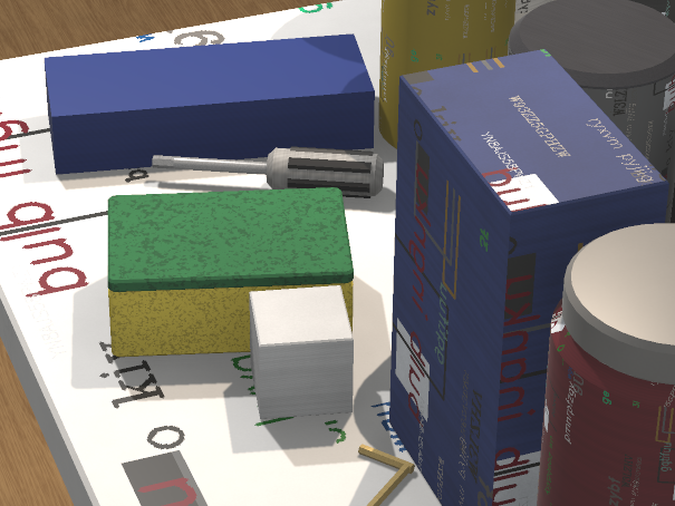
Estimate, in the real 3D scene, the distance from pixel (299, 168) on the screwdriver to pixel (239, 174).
about 0.038m

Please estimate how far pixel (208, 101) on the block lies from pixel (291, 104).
about 0.039m

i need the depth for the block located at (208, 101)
about 1.044m

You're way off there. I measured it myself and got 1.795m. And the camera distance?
1.795m

